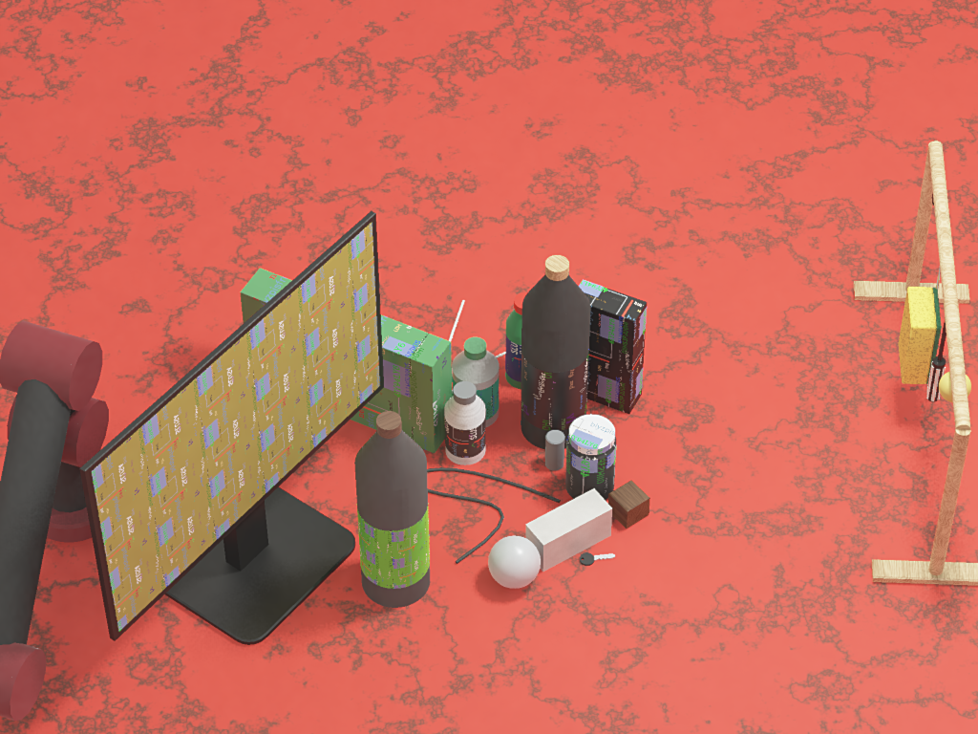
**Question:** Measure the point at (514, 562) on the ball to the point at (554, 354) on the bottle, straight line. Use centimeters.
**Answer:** Straight line: 27 centimeters.

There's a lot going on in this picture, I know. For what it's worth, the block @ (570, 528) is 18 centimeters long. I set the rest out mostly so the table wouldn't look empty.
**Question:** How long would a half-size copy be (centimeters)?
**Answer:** That would be 9 centimeters.

